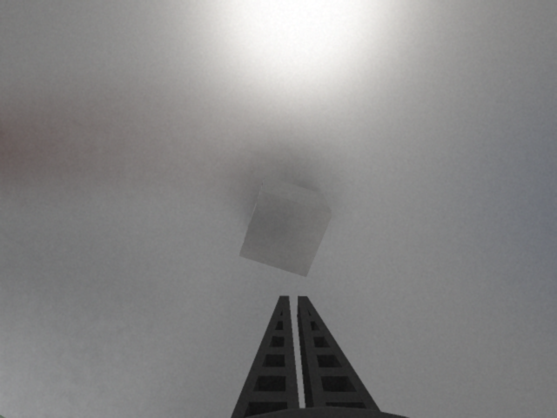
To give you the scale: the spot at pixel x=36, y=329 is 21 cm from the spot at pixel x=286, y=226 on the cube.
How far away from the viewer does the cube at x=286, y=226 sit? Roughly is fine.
16 cm from the camera.
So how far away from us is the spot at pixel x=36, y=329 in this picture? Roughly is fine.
That's 23 cm.
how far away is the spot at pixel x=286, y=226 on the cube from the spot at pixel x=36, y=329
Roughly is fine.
The stated value is 21 cm.
